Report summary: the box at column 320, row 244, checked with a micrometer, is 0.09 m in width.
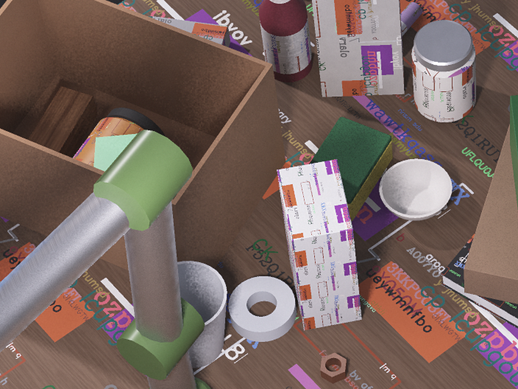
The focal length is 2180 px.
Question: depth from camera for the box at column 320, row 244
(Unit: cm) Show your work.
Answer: Real span = 9.0 cm (your figure)
Edge pixels: (288, 250), (353, 239)
Apparent span = √((353 − 288)² + (250 − 239)²) = 66 px
Distance = focal length × real span / apparent span = 2180 × 9.0 / 66 = 297.3 cm
